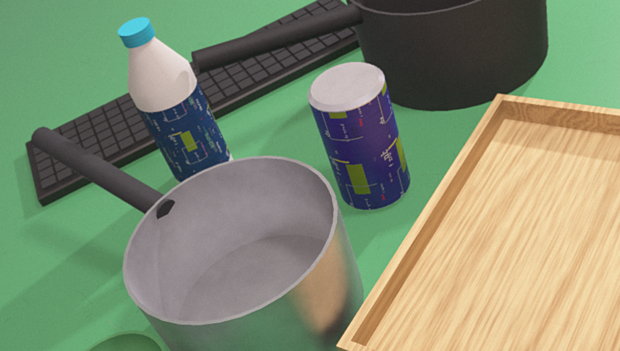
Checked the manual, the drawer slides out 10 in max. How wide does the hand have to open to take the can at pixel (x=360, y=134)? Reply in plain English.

Roughly 2.5 in.

